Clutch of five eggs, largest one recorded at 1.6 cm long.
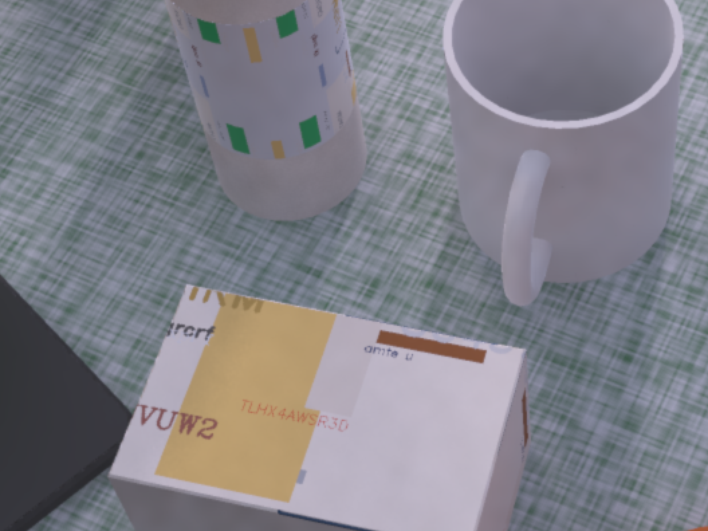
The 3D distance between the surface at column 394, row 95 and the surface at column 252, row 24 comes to 13.4 cm.
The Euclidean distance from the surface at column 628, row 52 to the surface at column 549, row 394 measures 13.3 cm.
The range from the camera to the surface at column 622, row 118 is 56.7 cm.
